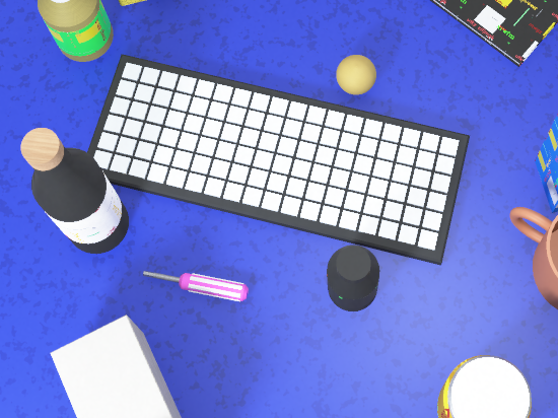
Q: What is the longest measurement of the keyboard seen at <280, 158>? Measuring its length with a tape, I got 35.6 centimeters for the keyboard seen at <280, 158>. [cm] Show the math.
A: Physical size = 35.6 cm (from the question)
So the length is 35.6 cm.
